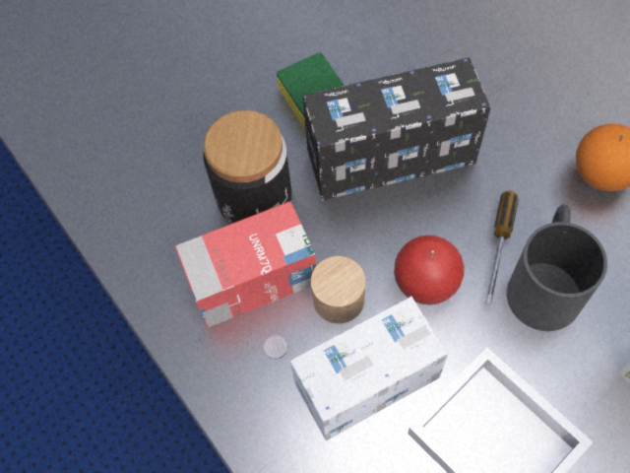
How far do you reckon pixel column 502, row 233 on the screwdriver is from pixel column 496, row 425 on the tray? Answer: 193 millimeters
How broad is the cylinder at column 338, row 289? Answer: 49 millimeters
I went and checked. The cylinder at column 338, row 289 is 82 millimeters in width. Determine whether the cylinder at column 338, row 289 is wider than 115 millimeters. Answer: No
